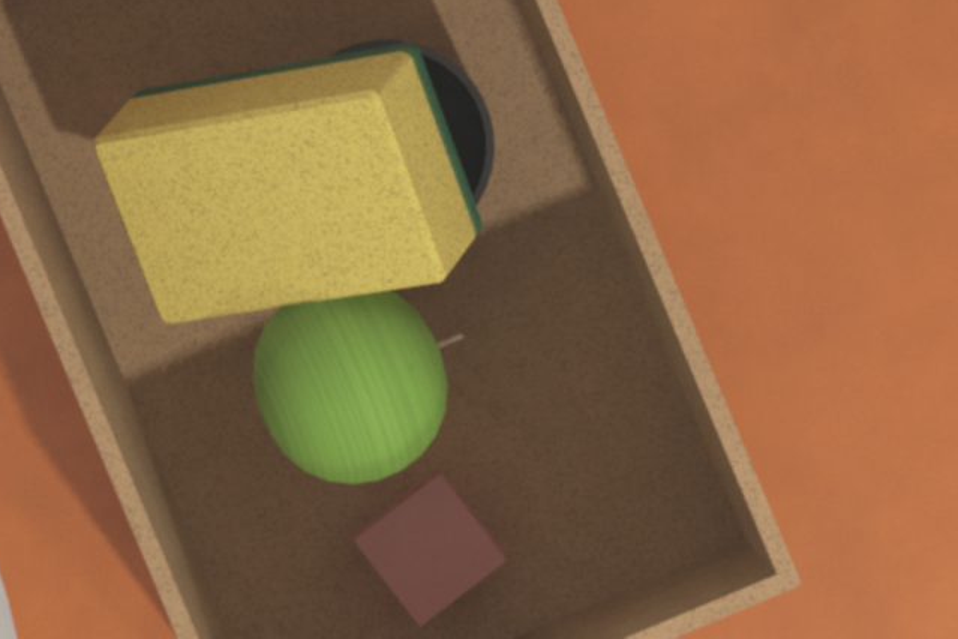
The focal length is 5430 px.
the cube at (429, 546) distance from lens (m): 1.95
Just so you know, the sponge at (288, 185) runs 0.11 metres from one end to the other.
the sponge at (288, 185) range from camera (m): 1.7
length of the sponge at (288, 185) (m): 0.11
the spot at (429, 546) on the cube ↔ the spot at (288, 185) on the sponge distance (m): 0.15
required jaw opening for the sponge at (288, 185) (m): 0.08
